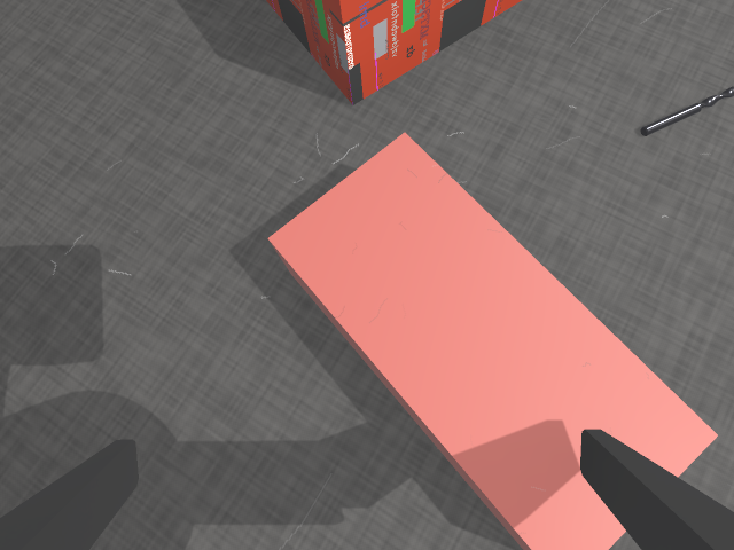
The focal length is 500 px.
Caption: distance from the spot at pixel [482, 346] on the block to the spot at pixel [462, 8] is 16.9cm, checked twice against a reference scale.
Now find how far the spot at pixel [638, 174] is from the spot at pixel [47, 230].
28.2cm
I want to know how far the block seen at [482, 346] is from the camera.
16.7cm
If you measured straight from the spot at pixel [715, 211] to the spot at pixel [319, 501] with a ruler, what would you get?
21.4cm
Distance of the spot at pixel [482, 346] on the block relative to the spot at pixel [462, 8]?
16.9cm
